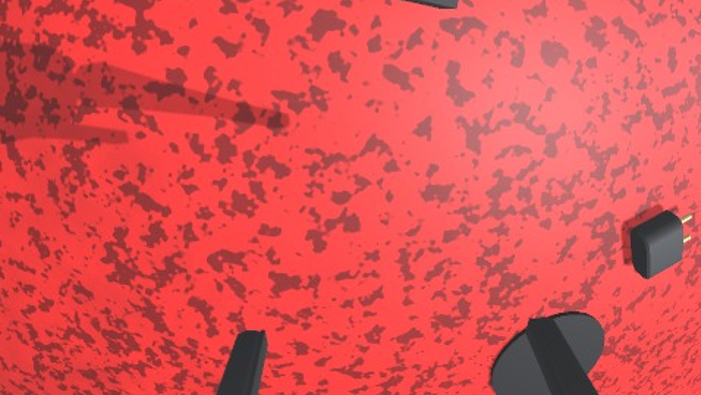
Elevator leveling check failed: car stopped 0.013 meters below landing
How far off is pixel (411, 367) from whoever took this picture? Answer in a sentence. That's 0.3 meters.
